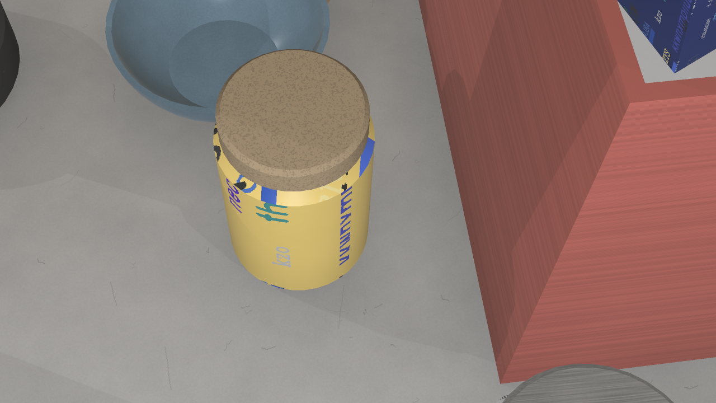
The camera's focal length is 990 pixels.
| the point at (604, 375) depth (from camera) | 317 millimeters. |
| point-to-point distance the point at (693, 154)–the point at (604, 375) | 79 millimeters. |
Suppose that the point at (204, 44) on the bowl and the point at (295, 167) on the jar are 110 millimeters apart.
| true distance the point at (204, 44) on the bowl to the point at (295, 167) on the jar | 110 millimeters. |
